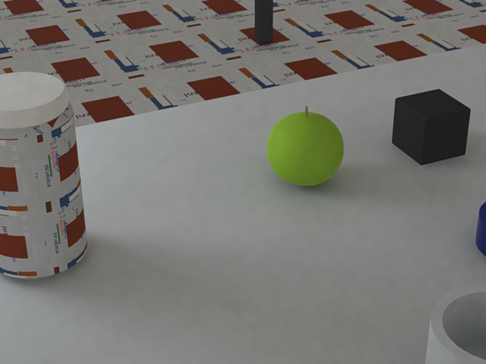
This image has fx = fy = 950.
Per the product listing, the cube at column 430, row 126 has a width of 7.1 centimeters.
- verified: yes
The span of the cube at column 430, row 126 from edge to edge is 7.1 centimeters.
